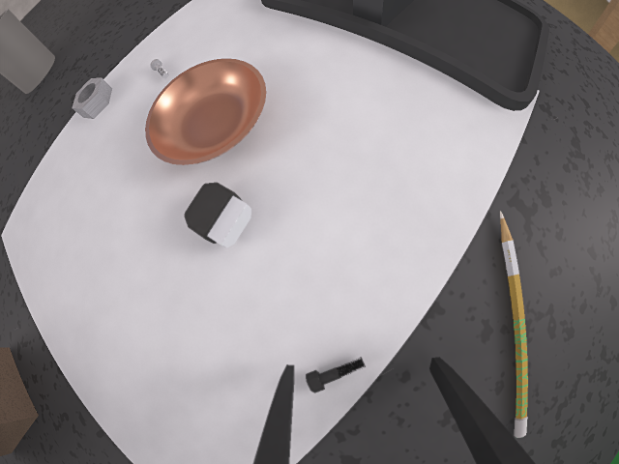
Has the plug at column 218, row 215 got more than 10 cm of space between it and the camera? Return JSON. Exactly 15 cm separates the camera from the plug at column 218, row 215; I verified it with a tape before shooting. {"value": true}
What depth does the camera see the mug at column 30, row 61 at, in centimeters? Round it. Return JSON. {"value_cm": 22}
